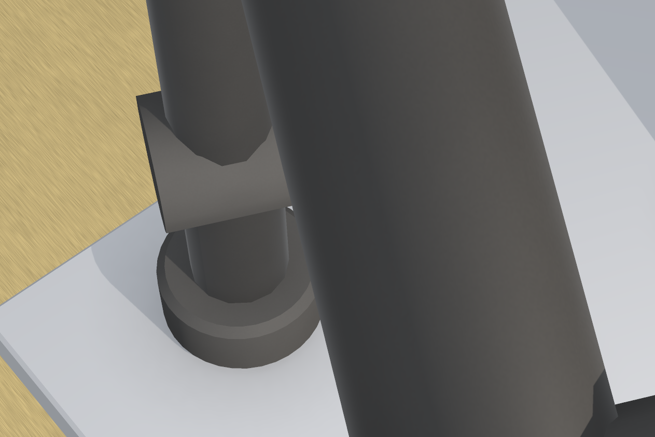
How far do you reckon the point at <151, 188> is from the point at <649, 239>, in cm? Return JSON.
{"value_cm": 115.4}

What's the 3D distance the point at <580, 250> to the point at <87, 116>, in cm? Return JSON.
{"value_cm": 122.9}

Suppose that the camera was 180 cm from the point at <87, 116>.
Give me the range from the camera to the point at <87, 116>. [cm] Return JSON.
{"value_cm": 180}

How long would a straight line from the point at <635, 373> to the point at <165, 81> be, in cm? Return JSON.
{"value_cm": 24.3}

